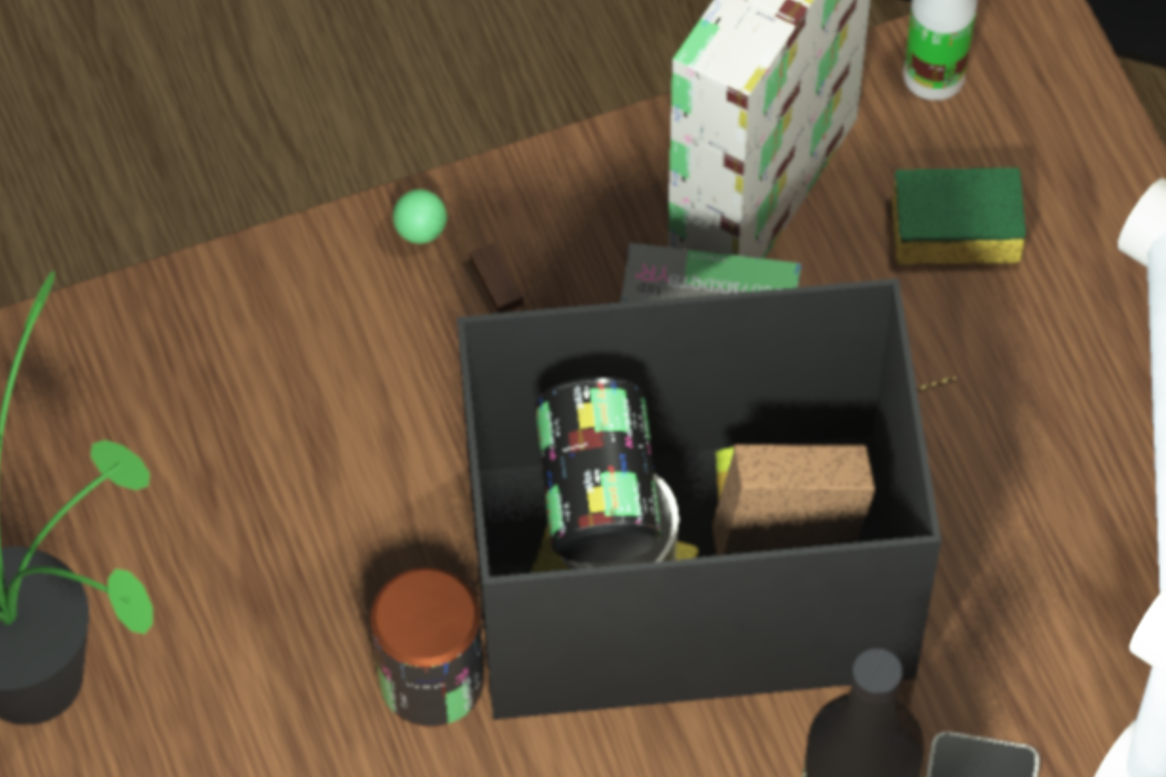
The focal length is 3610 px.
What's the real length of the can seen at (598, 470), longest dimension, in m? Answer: 0.12m
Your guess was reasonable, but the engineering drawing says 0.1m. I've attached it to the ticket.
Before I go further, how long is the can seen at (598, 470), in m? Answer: 0.1m
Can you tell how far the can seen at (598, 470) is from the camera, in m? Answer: 1.92m
